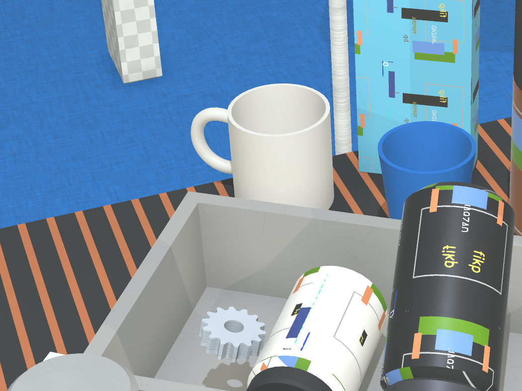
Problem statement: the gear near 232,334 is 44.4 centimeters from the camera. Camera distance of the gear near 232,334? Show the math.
Distance from the camera ≈ 44.4 cm (as stated)
There's nothing to calculate: the depth is 44.4 cm.
